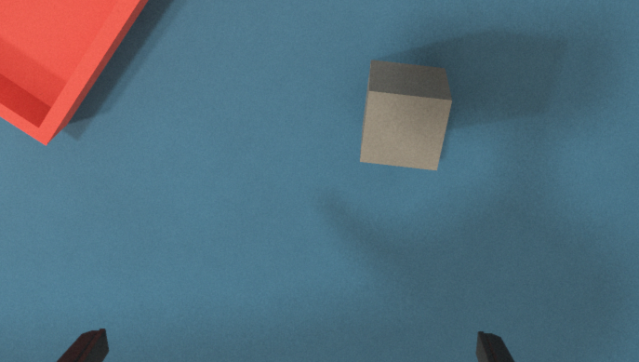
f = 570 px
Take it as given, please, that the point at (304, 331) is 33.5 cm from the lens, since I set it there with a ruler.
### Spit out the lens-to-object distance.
You said it's 33.5 cm.

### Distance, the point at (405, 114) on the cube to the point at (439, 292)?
It comes to 12.8 cm.

